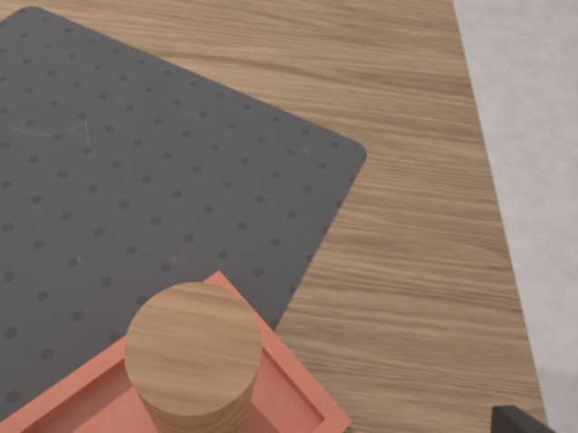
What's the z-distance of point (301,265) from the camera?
Around 24.2 centimeters.
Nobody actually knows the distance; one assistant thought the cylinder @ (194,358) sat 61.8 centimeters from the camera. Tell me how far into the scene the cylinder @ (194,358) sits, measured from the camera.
Around 12.3 centimeters.
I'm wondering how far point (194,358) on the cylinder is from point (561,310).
Around 118 centimeters.
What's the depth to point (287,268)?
Around 24 centimeters.
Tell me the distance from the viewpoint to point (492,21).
Around 174.6 centimeters.
